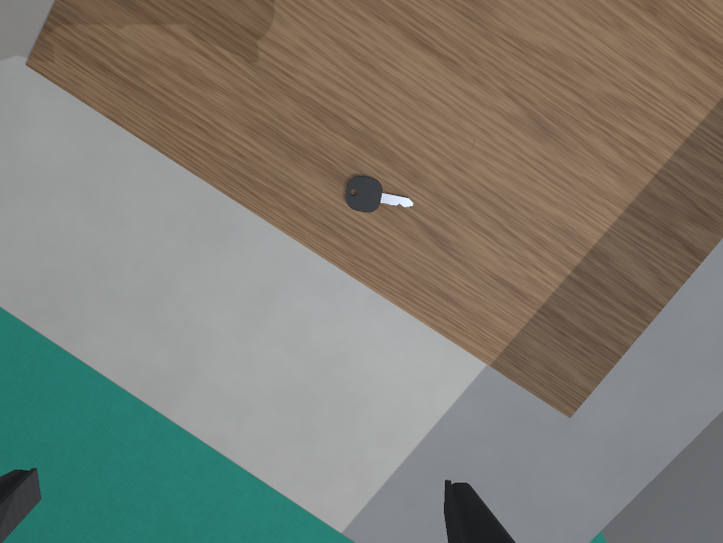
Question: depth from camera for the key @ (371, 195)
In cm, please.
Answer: roughly 35.6 centimetres

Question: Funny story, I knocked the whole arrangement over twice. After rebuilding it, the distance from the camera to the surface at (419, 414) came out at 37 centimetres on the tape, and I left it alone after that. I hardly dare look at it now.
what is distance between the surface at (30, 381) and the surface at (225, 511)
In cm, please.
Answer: roughly 41.4 centimetres

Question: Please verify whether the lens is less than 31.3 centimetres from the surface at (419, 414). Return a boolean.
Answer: false

